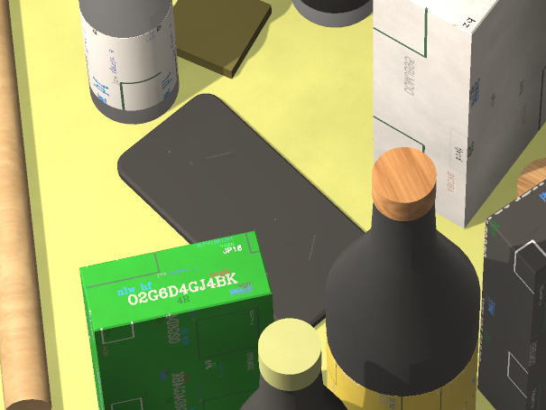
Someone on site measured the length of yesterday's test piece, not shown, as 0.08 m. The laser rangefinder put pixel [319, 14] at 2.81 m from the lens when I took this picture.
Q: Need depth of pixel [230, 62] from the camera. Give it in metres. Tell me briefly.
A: 2.79 m.
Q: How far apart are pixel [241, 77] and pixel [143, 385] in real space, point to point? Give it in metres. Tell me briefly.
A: I get 0.36 m.
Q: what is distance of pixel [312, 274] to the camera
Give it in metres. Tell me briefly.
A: It's 2.71 m away.
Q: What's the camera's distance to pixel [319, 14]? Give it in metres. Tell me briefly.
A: The depth is 2.81 m.
